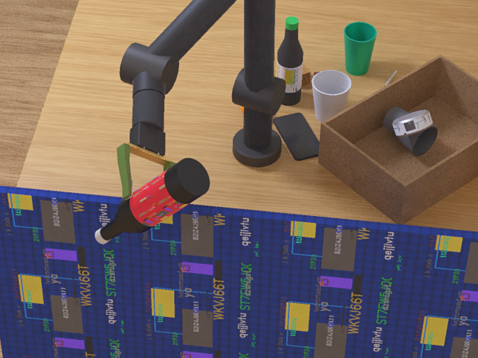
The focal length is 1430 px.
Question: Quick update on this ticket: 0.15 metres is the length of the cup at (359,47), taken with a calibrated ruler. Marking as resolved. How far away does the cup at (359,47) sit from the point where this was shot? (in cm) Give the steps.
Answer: True span = 15.0 cm, as given
Edge pixels: (360, 21), (360, 75)
Span in the image = 75 - 21 = 54 px
Depth = focal length · true span / span in the image = 1430 · 15.0 / 54 = 397.2 cm
